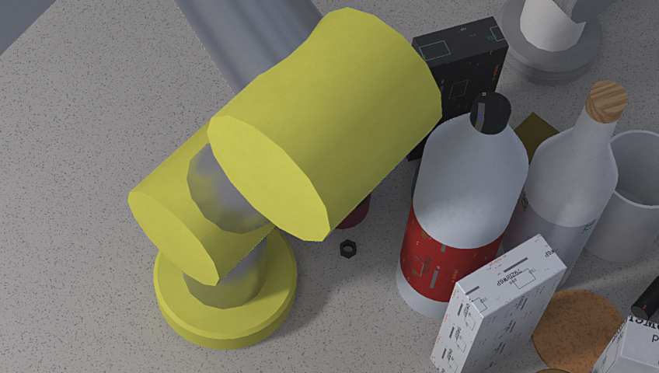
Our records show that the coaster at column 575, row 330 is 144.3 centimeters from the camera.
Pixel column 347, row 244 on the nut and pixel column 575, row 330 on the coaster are 30.7 centimeters apart.
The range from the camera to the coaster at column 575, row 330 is 144.3 centimeters.
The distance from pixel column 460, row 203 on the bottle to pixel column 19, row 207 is 61.7 centimeters.
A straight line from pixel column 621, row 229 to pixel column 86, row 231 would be 67.6 centimeters long.
